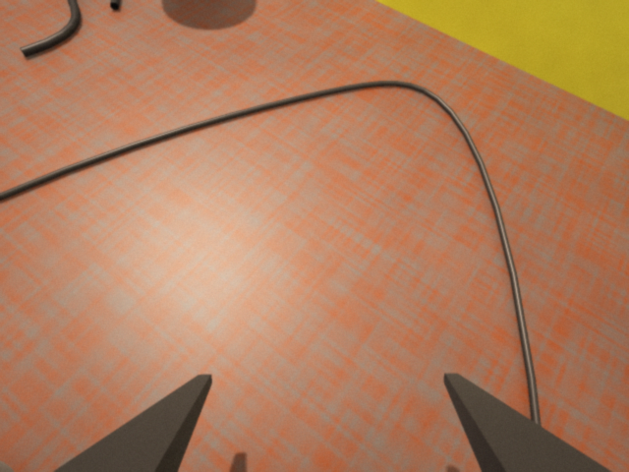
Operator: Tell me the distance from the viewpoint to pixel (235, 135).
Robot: 26.5 centimetres
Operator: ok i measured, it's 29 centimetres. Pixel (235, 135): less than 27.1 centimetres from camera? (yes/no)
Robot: no
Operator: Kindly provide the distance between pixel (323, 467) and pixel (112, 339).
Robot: 12.4 centimetres
